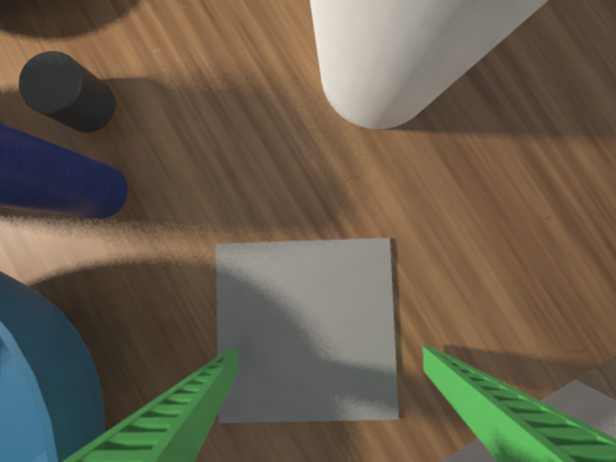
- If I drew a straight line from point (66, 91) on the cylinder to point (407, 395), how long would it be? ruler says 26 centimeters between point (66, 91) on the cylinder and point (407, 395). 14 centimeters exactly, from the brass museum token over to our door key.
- 26 centimeters
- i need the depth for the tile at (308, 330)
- 16 centimeters
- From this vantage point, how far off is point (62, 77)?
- 14 centimeters
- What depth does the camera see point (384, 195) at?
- 16 centimeters
